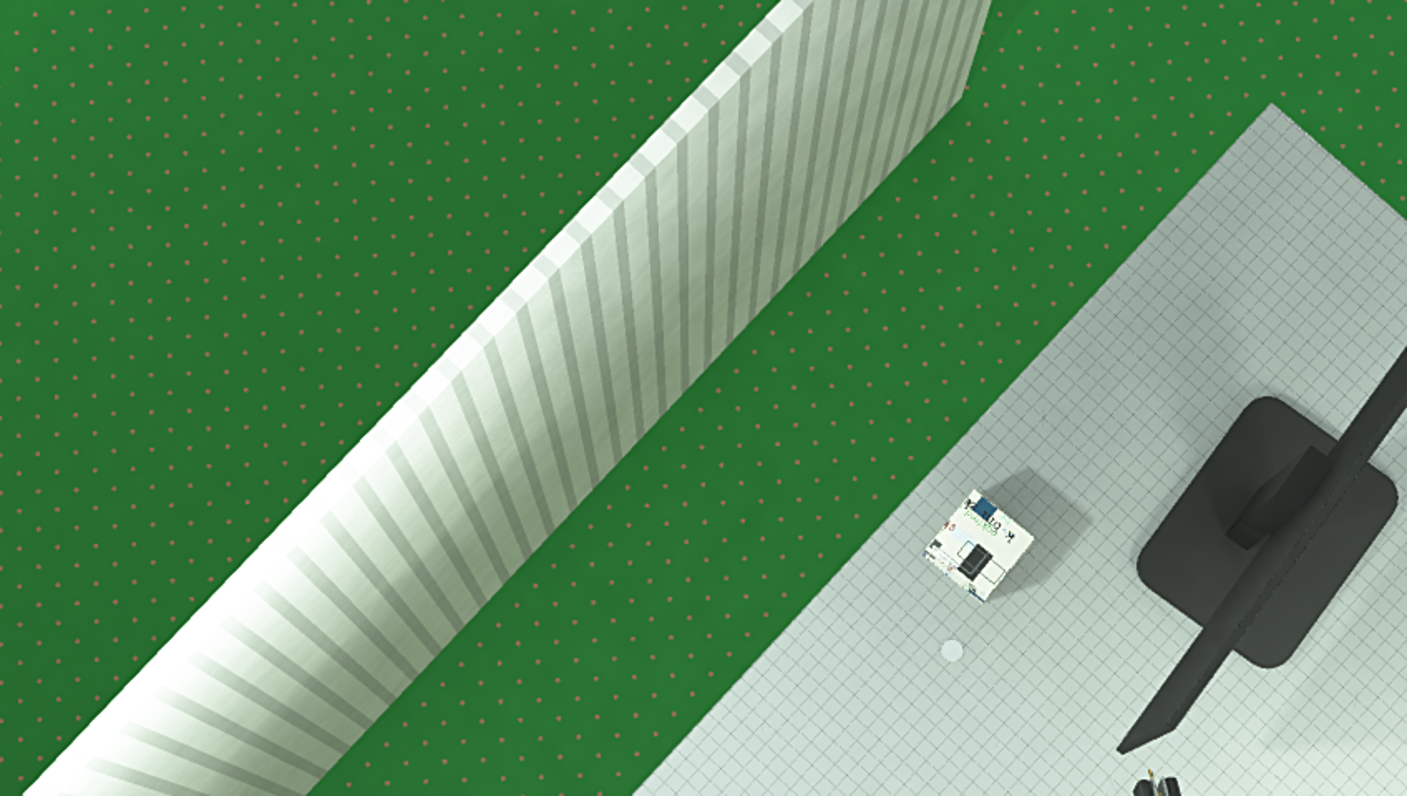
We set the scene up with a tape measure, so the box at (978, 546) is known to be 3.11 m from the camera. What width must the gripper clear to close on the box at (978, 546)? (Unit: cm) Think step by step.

Distance from the camera = 311.0 cm (as stated)
Endpoints: (947, 521), (1008, 570)
Size in pixels = sqrt((1008 - 947)**2 + (570 - 521)**2) = 78 px
Focal length ~ 3350 px
Actual size = distance from the camera * size in pixels / focal length = 311.0 * 78 / 3350 = 7.2 cm
